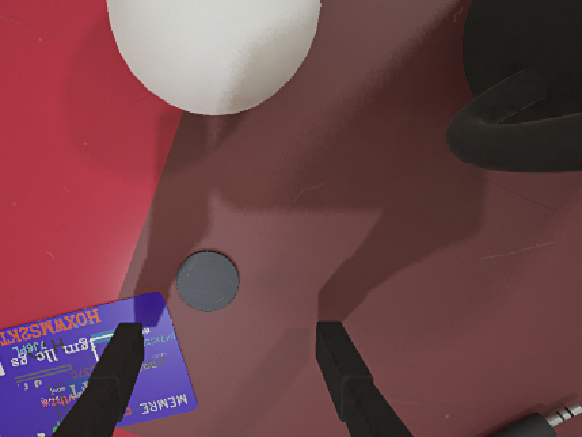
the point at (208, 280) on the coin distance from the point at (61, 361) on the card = 0.07 m
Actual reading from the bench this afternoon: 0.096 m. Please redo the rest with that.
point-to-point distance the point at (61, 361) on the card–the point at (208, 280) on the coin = 0.096 m
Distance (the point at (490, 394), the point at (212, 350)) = 0.155 m
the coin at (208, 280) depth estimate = 0.196 m
